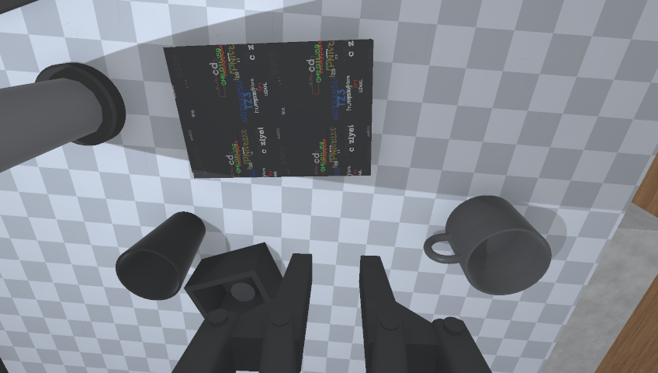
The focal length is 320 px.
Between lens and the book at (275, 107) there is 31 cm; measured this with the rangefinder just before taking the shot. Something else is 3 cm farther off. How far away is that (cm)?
34 cm.
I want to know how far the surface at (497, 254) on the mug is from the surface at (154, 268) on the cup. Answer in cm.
Approx. 40 cm.
